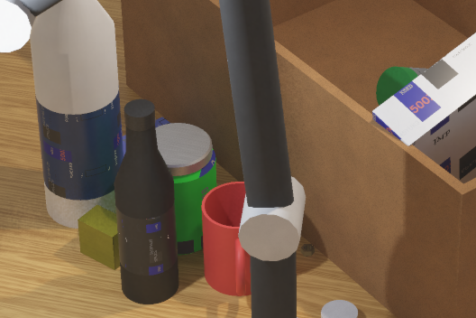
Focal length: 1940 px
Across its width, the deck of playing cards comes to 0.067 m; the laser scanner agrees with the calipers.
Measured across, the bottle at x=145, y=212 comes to 0.06 m.
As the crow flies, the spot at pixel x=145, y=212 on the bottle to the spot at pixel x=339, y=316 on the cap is 0.23 m.
